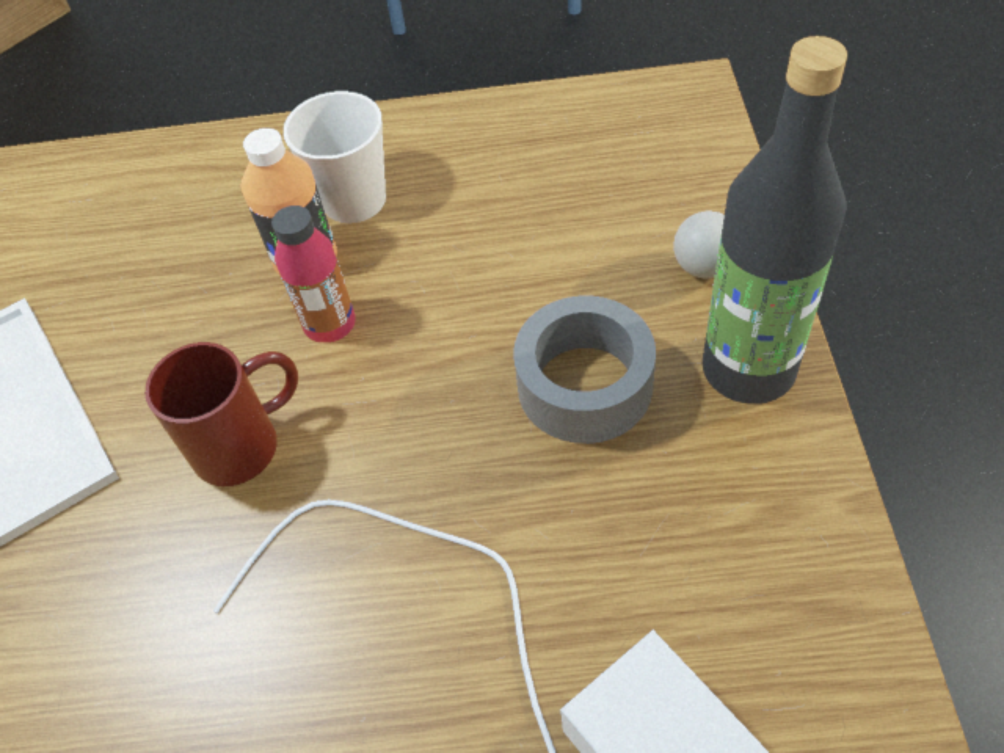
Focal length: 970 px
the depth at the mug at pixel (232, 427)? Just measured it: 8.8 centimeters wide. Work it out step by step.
True span = 8.8 cm, as given
Edge pixels: (146, 385), (273, 427)
Span in the image = √((273 - 146)² + (427 - 385)²) = 134 px
Depth = focal length × true span / span in the image = 970 × 8.8 / 134 = 63.7 cm
